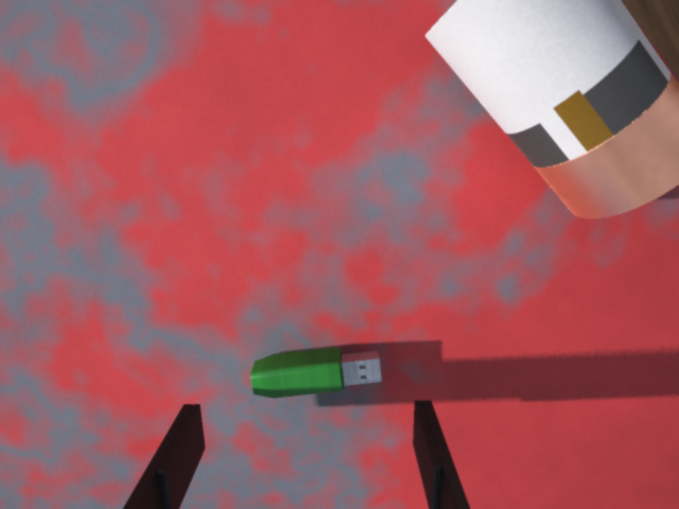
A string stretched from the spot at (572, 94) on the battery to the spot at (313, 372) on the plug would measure 96 millimetres.
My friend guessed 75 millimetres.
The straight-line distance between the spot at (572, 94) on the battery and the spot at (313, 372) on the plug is 96 millimetres.
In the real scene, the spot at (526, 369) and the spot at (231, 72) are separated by 130 millimetres, point to point.
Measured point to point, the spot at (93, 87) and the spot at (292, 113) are 54 millimetres apart.
